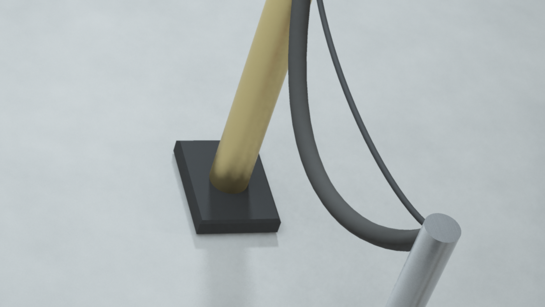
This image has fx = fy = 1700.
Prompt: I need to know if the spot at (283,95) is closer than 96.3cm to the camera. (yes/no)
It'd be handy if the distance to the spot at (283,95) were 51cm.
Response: no

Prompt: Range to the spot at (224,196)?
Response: about 123.7cm

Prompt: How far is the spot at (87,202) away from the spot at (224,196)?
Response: about 10cm

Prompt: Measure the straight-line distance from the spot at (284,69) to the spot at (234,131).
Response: about 6.7cm

